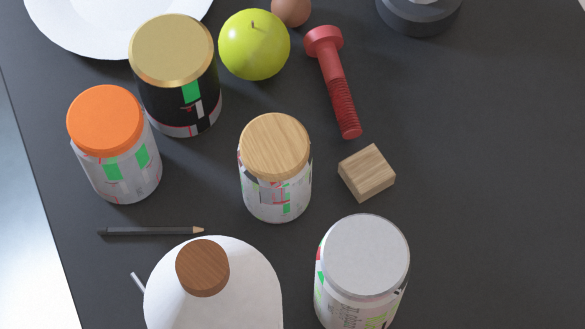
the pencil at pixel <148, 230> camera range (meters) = 0.87
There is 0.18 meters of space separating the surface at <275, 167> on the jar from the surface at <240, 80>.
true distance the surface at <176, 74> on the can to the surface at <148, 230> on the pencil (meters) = 0.15
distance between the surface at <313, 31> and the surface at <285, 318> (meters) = 0.27
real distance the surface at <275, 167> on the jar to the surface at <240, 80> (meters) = 0.18
